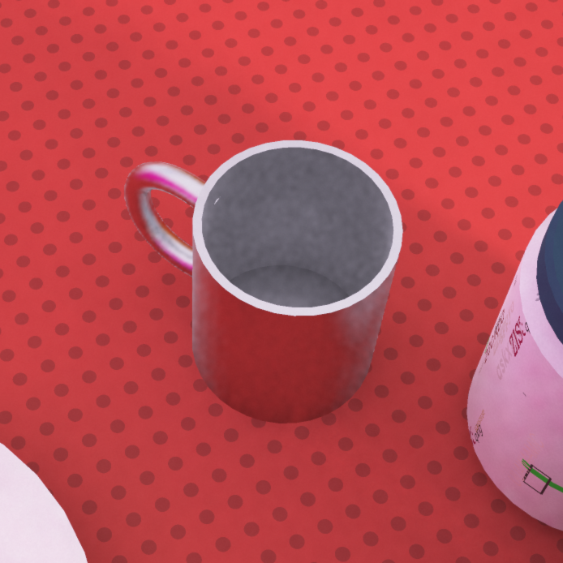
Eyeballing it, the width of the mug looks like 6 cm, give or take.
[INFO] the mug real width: 8 cm
